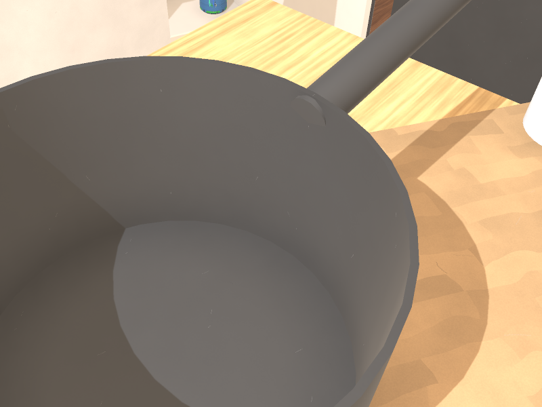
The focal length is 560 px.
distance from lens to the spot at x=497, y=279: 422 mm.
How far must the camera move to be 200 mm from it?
222 mm
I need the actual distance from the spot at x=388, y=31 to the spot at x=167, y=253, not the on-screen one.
221 mm
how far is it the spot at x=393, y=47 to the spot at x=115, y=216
233 mm
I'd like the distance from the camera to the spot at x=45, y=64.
757 mm
